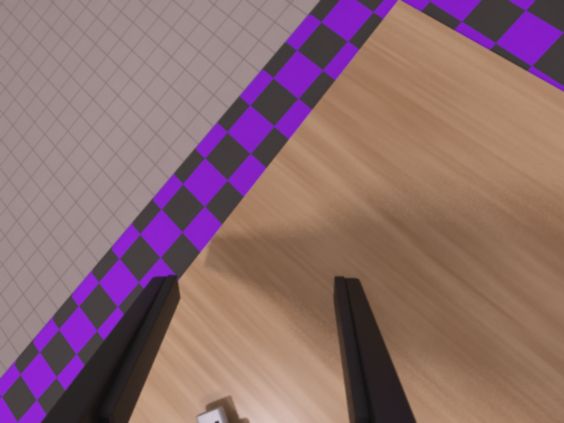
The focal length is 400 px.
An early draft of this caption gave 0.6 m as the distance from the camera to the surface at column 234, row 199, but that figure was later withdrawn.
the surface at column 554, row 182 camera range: 0.09 m.
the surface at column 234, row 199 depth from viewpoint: 0.12 m.
